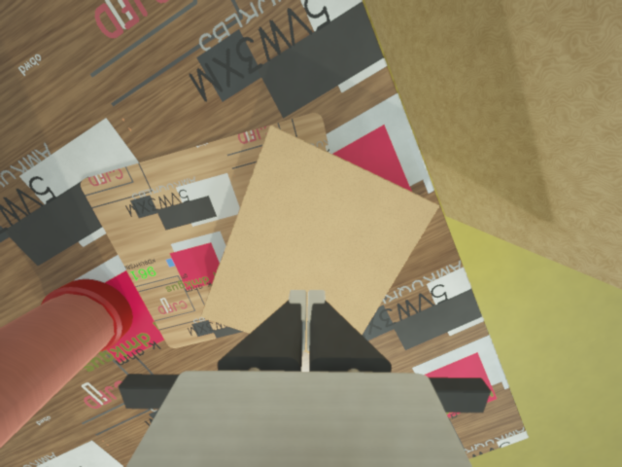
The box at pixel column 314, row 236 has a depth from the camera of 9.4 inches.
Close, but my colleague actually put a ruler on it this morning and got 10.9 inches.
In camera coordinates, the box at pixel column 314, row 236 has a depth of 10.9 inches.
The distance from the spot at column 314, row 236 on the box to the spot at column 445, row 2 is 33 inches.
